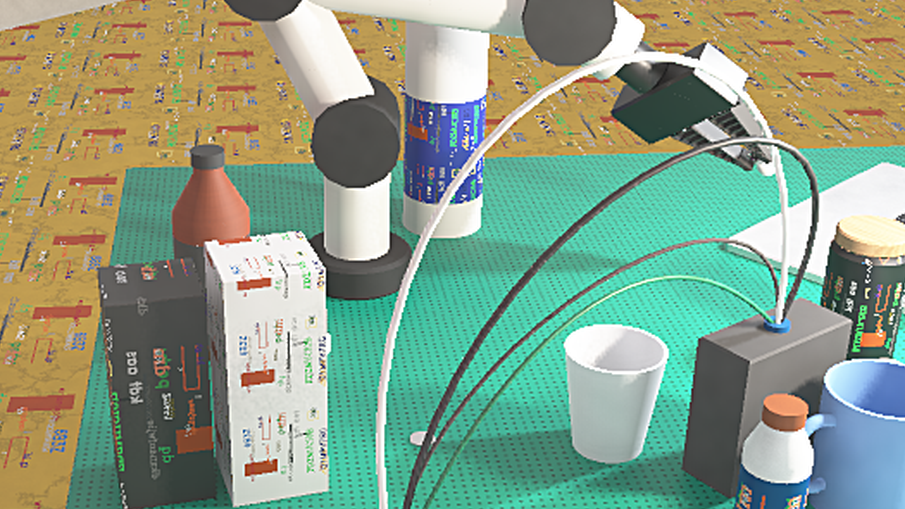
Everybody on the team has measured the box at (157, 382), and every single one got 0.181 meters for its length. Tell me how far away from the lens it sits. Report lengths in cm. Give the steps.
Actual size ≈ 18.1 cm (your figure)
Edge pixels: (148, 263), (171, 502)
Apparent size = √((171 - 148)² + (502 - 263)²) = 240 px
Focal length ≈ 1370 px
Distance from the camera = focal length × actual size / apparent size = 1370 × 18.1 / 240 = 103.3 cm
